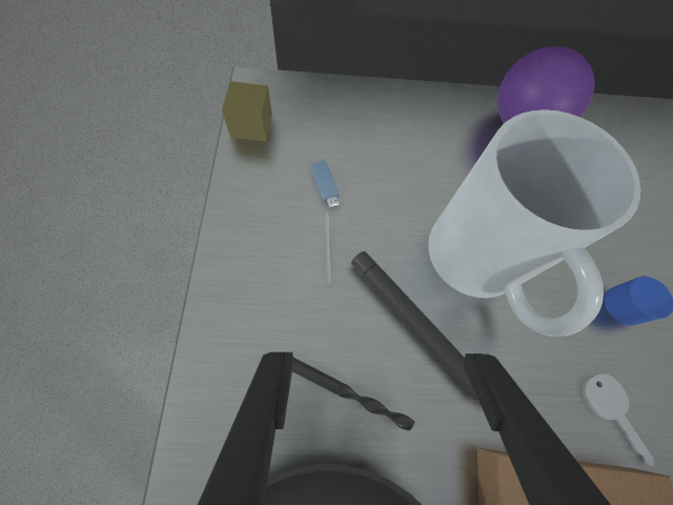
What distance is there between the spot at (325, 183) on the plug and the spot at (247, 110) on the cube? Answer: Approximately 79 mm.
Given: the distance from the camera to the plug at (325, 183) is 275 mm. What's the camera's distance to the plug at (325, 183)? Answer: 275 mm.
